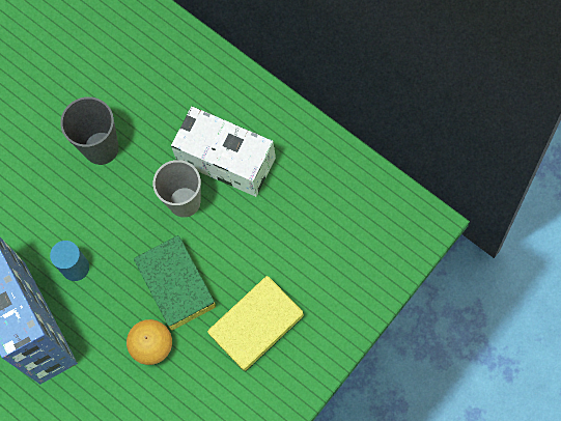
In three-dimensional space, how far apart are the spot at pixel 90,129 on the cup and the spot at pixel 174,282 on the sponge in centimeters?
27
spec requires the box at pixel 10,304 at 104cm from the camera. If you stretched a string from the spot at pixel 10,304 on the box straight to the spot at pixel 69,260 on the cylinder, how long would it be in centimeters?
17
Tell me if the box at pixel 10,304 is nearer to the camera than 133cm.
no
